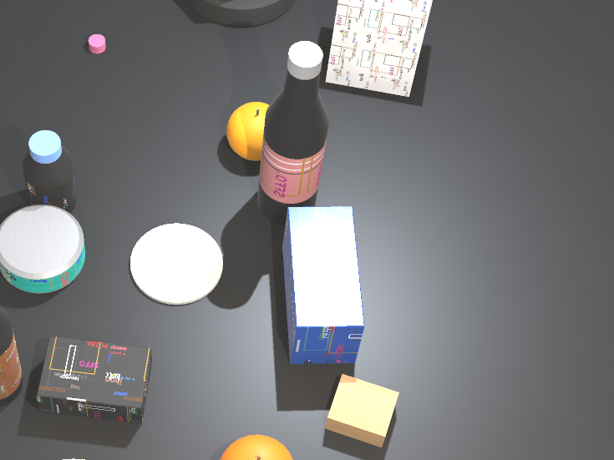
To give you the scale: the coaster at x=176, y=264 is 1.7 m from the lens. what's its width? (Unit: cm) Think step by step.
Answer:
Distance ≈ 170.0 cm (from the question)
Endpoints: (130, 264), (222, 264)
Span in the image = 222 - 130 = 92 px
Focal length ≈ 1330 px
True span = distance · span in the image / focal length = 170.0 · 92 / 1330 = 11.8 cm
